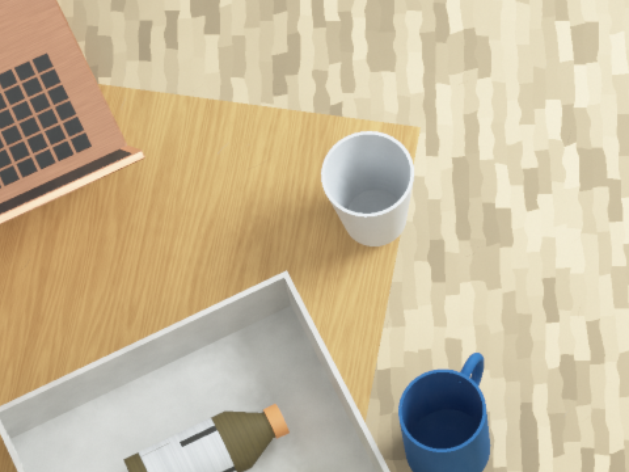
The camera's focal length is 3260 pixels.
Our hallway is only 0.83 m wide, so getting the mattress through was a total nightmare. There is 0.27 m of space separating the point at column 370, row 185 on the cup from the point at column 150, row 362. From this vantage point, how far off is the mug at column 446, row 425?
2.99 m.
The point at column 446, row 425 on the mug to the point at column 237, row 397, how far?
It comes to 0.2 m.
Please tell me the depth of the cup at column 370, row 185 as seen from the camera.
Depth: 3.08 m.
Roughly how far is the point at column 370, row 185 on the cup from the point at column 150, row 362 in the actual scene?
Straight line: 0.27 m.
